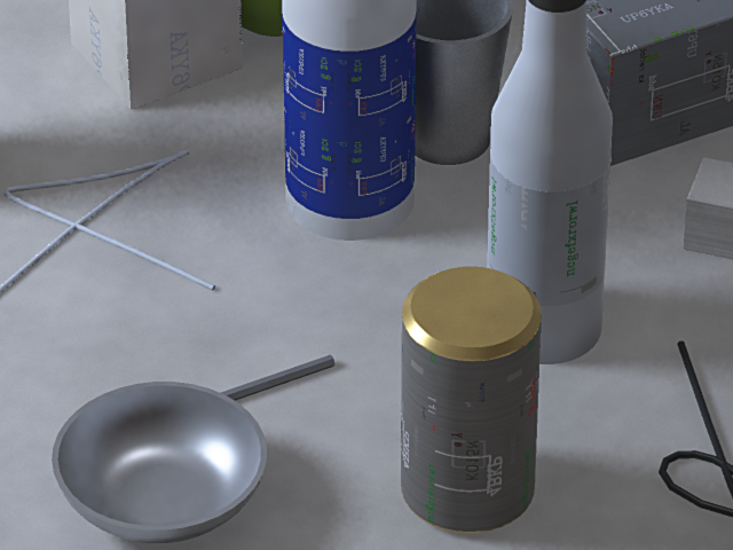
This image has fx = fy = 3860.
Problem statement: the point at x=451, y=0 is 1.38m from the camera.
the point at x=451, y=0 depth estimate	1.38m.
